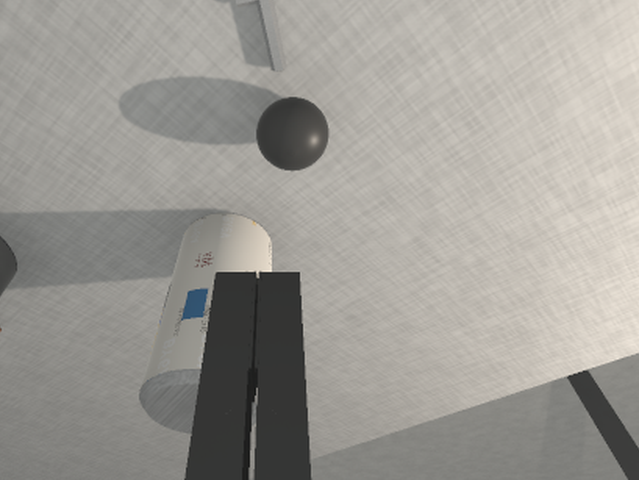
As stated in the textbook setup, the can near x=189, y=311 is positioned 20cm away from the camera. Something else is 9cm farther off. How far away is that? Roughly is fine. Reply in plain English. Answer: That comes to 29cm.
